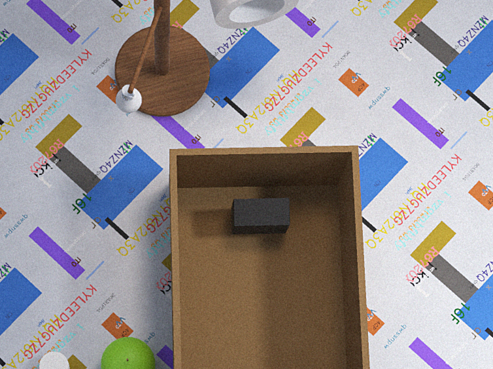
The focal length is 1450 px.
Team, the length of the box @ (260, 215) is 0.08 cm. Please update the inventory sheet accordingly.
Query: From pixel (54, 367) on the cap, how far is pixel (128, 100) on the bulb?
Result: 0.42 m
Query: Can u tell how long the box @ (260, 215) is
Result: I think there's been a mix-up: it looks like 0.08 m, not 0.08 cm.
